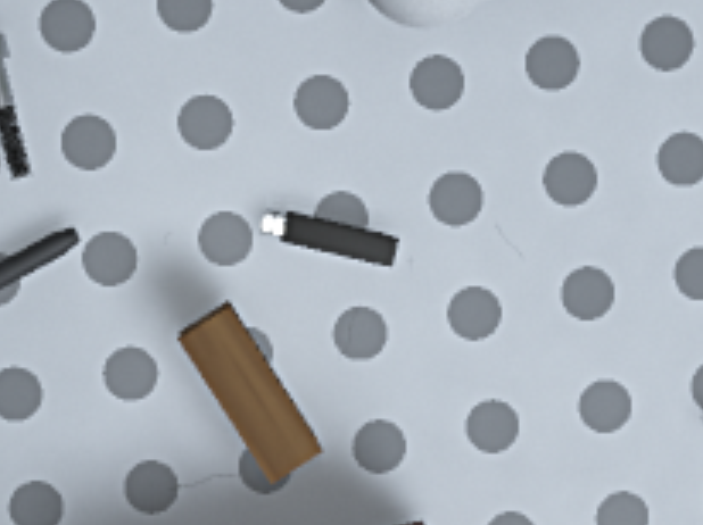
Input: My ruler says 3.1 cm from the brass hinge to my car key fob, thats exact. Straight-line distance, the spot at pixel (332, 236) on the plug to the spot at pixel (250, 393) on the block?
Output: Roughly 6 cm.
